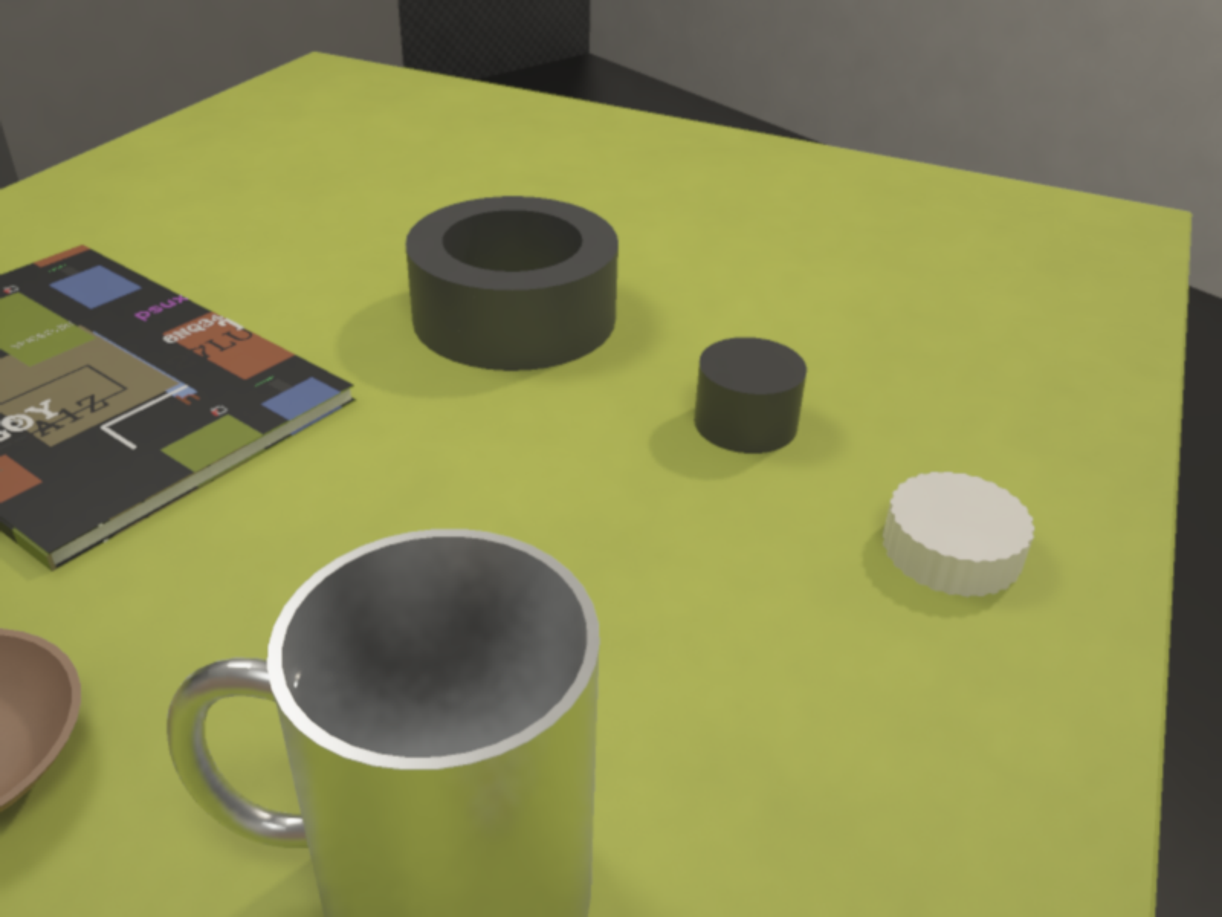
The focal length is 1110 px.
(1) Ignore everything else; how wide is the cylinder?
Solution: ~0.049 metres
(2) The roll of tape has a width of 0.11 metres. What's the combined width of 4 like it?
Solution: 0.44 metres
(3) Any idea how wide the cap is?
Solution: ~0.057 metres
